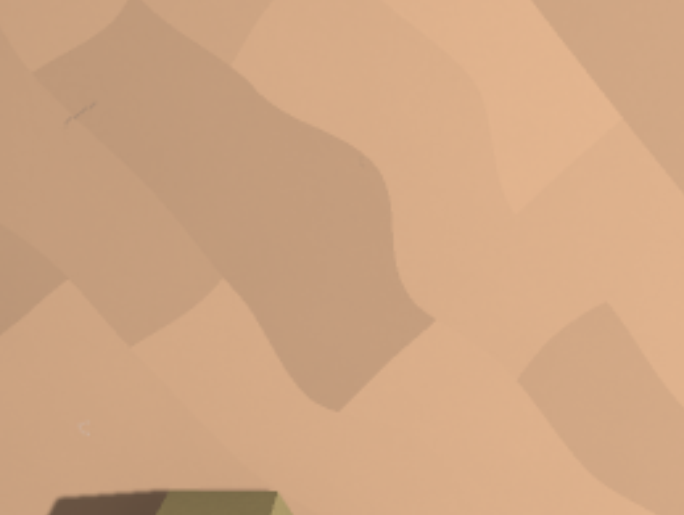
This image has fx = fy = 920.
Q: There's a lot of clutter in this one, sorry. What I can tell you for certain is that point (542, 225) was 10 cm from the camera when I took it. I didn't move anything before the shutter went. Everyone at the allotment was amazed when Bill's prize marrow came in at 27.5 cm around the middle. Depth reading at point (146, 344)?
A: 10.6 cm.
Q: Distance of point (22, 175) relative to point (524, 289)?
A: 5.6 cm.
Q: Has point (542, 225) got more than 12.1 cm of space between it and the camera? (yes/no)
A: No.
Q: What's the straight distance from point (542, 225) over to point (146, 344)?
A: 4.6 cm.
